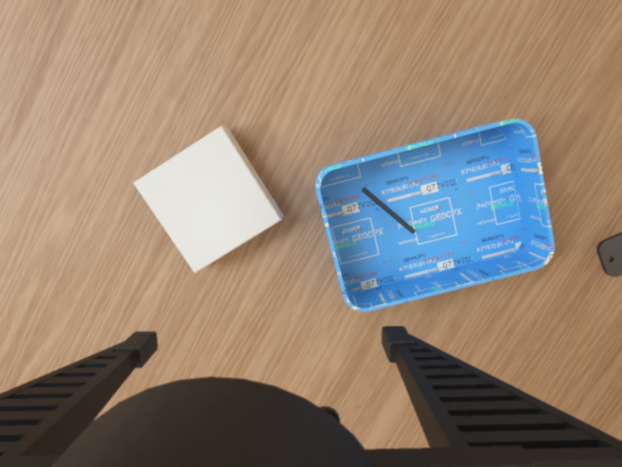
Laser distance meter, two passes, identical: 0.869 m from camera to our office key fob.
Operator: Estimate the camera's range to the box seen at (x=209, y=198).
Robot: about 0.266 m
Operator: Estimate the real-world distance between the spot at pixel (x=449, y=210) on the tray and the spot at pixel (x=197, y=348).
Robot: about 0.197 m
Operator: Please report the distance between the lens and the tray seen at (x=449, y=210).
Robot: about 0.288 m
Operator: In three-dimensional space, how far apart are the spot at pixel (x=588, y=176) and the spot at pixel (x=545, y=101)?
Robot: about 0.058 m
